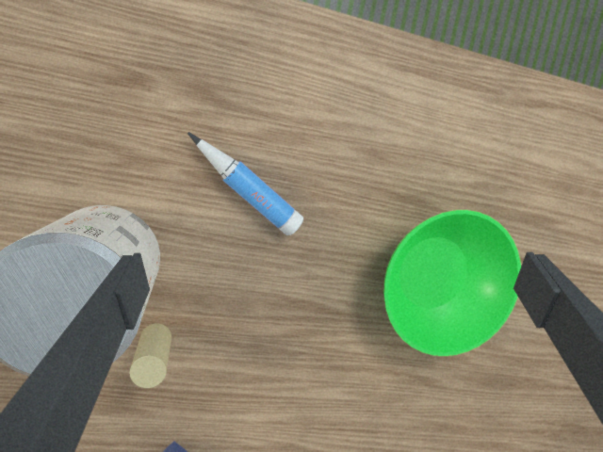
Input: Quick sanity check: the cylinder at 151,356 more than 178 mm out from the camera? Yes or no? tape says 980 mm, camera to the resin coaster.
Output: Yes.
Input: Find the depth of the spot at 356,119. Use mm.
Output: About 335 mm.
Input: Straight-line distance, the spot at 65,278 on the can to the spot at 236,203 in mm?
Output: About 142 mm.
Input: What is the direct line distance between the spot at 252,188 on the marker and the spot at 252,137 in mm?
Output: About 40 mm.
